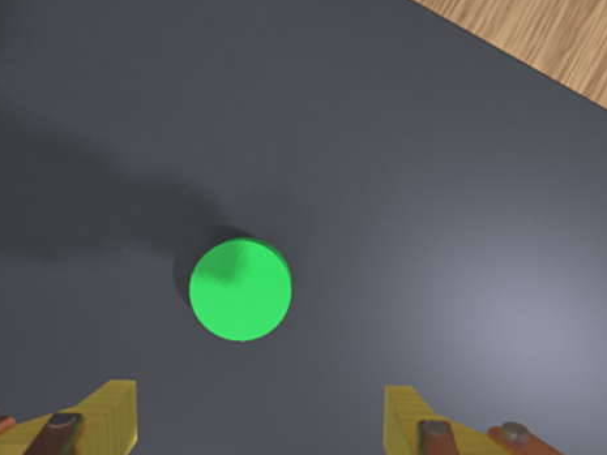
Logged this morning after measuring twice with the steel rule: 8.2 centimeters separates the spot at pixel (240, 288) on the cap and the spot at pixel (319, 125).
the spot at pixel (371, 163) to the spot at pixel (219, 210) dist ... 7.4 centimeters.
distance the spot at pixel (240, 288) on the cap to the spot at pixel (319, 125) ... 8.2 centimeters.
